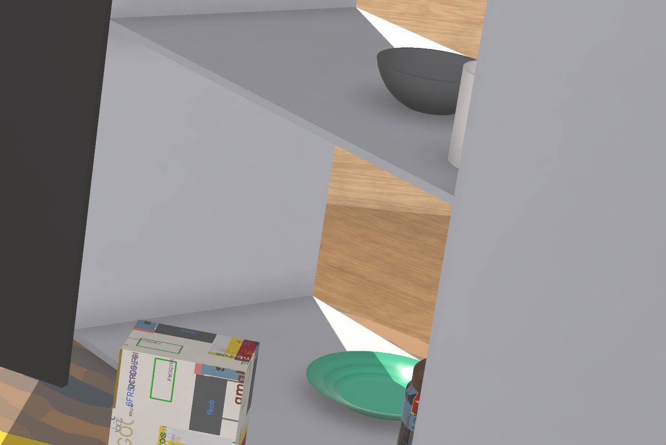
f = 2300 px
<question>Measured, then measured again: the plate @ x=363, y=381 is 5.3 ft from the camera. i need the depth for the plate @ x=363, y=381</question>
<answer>5.3 ft</answer>
